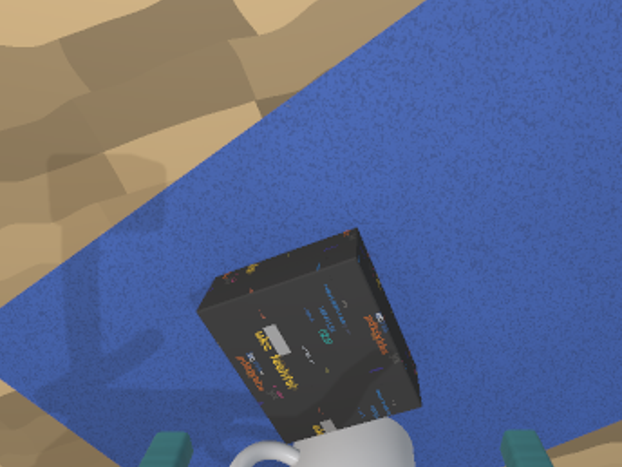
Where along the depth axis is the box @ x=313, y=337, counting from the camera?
Somewhere near 20.3 cm.
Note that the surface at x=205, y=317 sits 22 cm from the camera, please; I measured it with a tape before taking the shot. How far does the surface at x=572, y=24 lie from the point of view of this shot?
18 cm from the camera.
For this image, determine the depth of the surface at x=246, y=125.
21.5 cm.
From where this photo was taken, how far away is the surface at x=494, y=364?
25.7 cm from the camera.
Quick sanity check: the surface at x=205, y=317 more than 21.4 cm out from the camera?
yep
